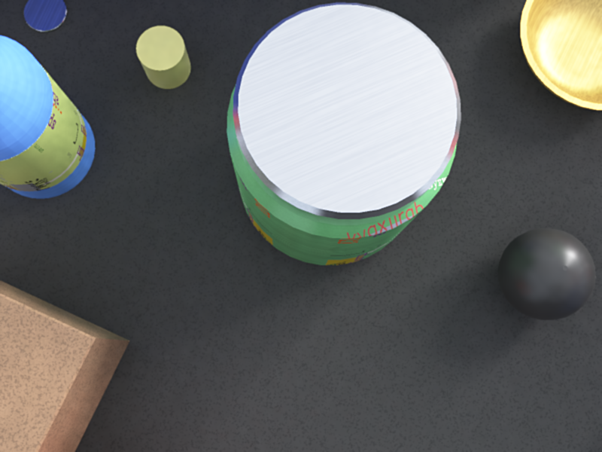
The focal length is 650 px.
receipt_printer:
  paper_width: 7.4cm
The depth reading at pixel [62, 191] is 32.5cm.
